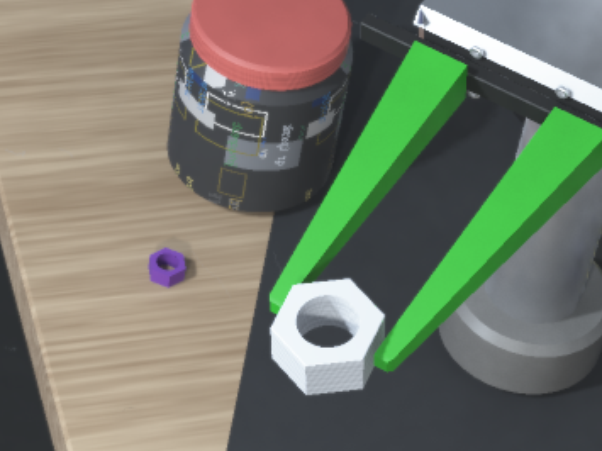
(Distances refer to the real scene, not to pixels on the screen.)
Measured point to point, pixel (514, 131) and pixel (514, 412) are 0.187 meters apart.
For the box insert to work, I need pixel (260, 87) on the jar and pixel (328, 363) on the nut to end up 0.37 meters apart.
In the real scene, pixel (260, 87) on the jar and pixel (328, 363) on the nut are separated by 0.398 meters, point to point.
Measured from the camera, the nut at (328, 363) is 0.815 meters away.
